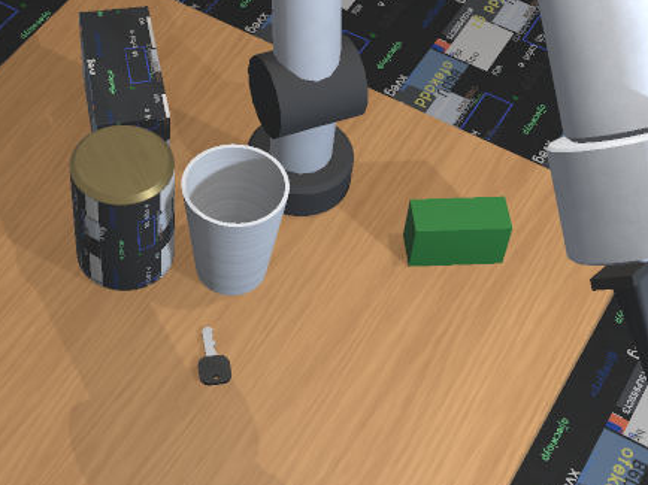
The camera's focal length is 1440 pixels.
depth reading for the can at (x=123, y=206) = 990 millimetres
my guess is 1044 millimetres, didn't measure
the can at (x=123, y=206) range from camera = 990 millimetres
